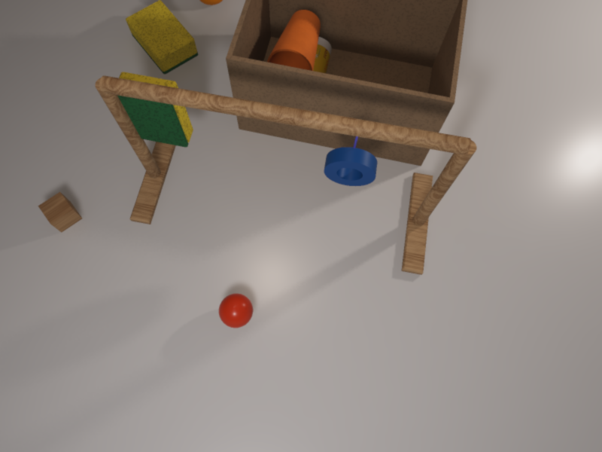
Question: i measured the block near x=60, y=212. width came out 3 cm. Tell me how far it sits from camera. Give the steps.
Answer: Real size = 3.0 cm (given)
Opposite edges: (48, 220), (72, 204)
Apparent size = sqrt((72 - 48)^2 + (220 - 204)^2) = 29 px
Focal length ≈ 480 px
Depth = focal length * real size / apparent size = 480 * 3.0 / 29 = 49.7 cm
